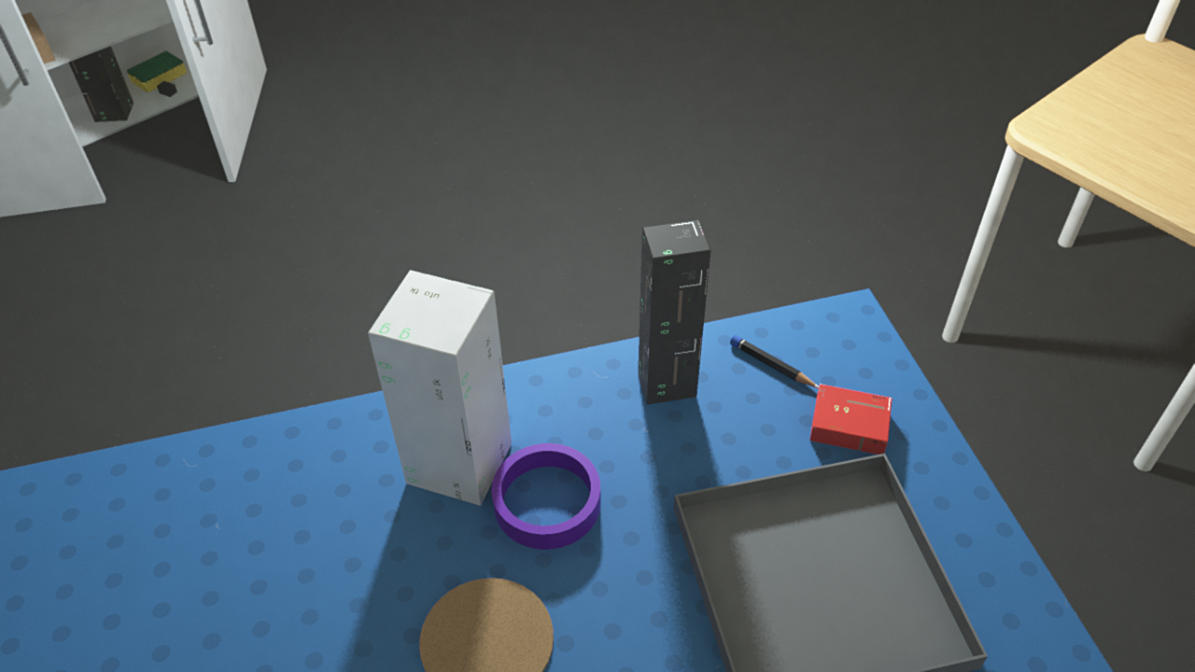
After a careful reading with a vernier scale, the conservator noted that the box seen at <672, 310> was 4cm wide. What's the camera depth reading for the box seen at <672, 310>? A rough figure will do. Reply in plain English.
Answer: The depth is 65cm.
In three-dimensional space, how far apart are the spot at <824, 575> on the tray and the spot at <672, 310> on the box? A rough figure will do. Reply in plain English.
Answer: It comes to 18cm.
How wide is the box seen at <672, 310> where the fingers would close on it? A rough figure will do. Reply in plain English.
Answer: 4cm
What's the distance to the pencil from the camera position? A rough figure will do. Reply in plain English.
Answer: It's 73cm away.
